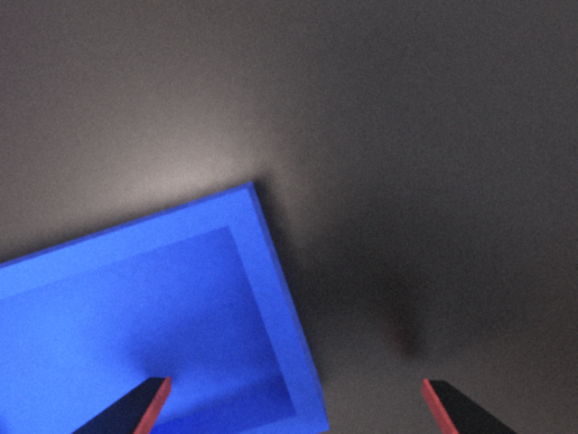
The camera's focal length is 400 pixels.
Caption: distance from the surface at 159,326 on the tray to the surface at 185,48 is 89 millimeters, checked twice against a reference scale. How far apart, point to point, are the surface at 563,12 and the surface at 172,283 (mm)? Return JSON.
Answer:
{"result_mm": 148}
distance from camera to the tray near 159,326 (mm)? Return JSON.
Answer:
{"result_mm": 132}
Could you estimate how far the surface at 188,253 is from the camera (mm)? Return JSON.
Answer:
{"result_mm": 128}
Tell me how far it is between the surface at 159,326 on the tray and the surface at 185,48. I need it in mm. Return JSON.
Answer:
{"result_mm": 89}
